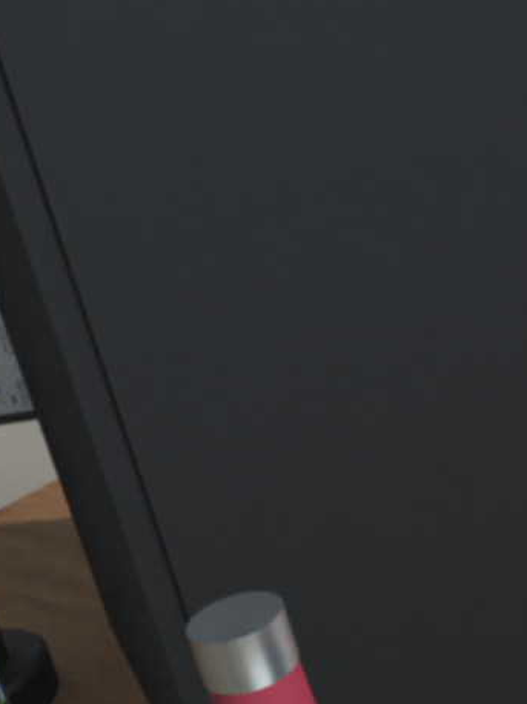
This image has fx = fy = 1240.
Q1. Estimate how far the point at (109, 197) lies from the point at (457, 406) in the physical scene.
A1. Roughly 18.5 cm.

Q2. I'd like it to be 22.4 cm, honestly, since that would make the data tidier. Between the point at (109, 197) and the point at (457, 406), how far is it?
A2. Roughly 18.5 cm.

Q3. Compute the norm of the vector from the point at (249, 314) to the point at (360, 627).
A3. Roughly 15.6 cm.

